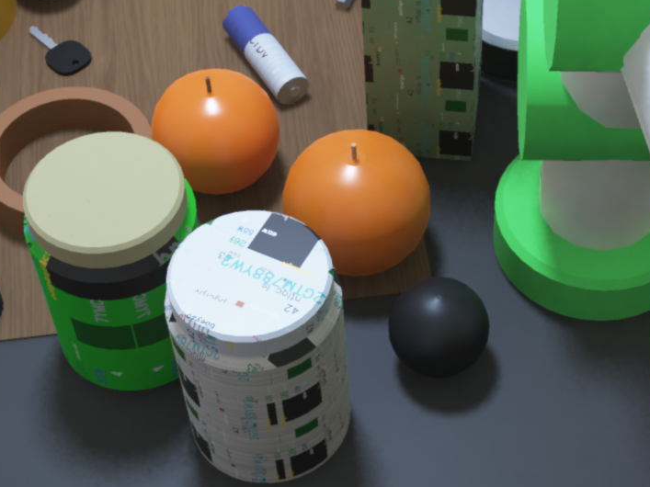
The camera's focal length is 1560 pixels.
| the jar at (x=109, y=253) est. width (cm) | 7 |
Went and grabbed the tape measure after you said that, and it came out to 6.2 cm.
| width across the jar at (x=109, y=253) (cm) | 6.2 |
